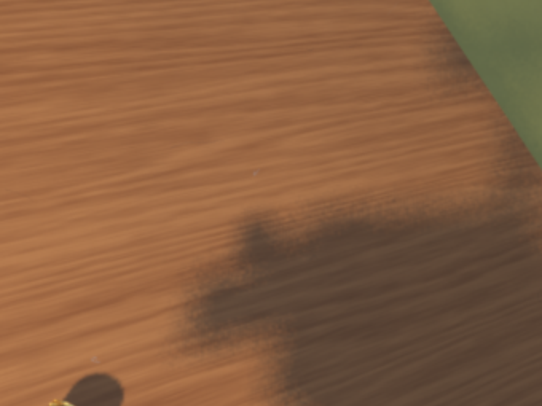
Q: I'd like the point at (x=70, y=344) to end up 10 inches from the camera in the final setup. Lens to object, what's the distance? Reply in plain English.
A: I'd estimate 12.2 inches.
